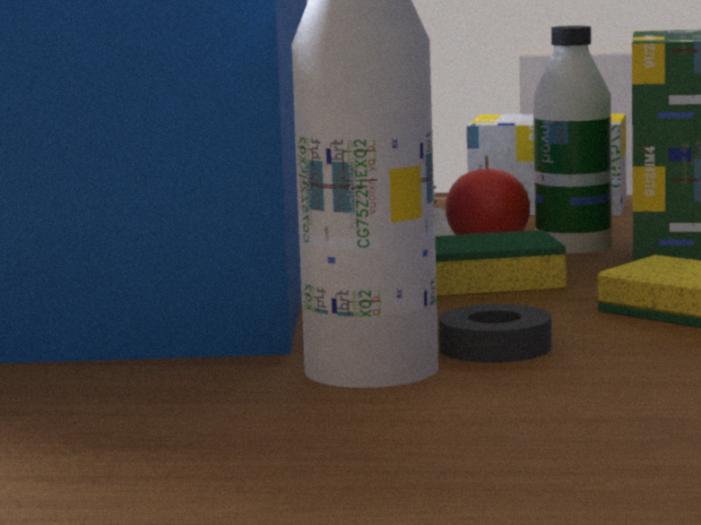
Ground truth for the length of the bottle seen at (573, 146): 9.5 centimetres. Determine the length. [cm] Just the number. 9.5
